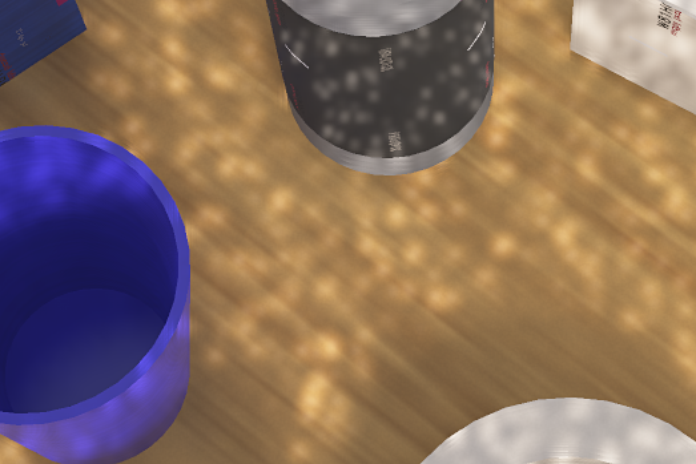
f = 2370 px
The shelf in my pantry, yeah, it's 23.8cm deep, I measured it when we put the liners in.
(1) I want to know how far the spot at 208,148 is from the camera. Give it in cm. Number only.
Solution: 72.3
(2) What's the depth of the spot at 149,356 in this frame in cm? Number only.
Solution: 60.2
